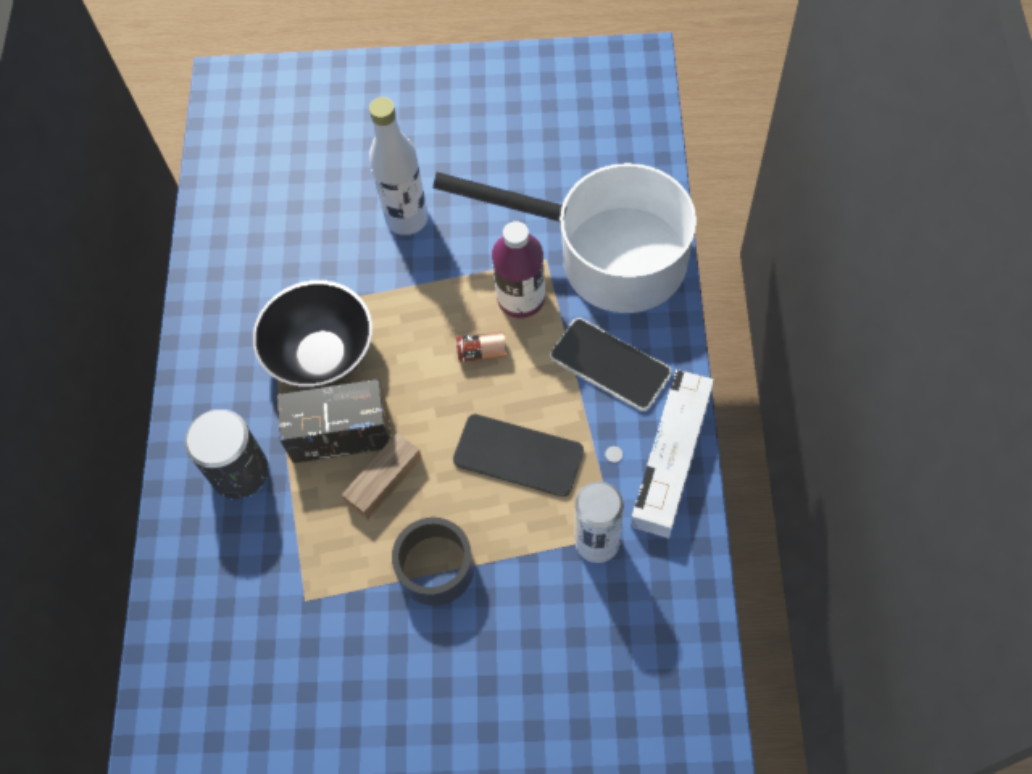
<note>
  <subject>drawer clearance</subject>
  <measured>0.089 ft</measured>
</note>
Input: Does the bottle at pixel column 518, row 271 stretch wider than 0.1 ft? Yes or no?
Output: yes
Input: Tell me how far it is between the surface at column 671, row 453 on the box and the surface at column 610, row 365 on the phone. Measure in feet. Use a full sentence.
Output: As the crow flies, the surface at column 671, row 453 on the box to the surface at column 610, row 365 on the phone is 0.5 ft.
